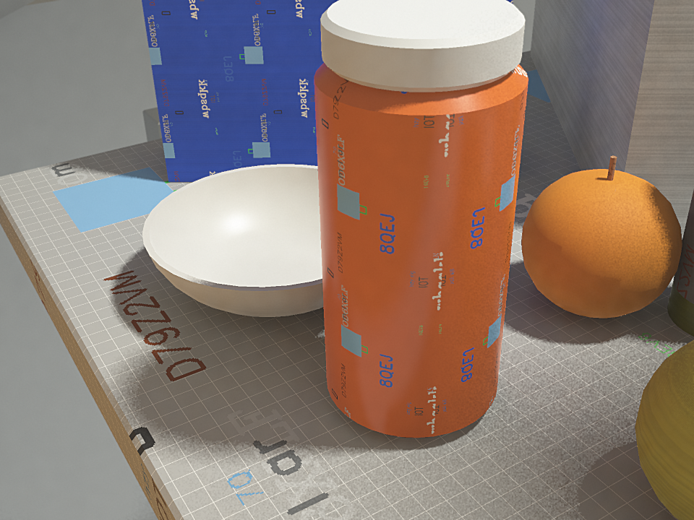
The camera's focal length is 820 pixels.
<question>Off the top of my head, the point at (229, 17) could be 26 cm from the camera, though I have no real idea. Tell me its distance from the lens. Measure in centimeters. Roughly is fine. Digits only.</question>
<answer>43</answer>
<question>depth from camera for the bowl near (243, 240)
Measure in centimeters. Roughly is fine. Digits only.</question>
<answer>41</answer>
